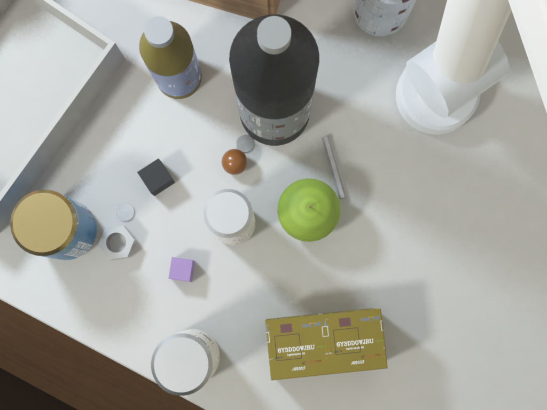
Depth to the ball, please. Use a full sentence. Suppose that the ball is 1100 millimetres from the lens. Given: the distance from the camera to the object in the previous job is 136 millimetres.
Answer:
Along the camera's viewing axis, the ball is 1100 millimetres out.
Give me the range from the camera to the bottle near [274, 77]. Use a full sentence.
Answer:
The z-distance from the camera to the bottle near [274, 77] is 851 millimetres.
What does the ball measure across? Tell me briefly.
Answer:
The ball has a width of 34 millimetres.
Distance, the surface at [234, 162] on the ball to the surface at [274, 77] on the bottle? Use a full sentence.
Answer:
A straight line from the surface at [234, 162] on the ball to the surface at [274, 77] on the bottle would be 265 millimetres long.
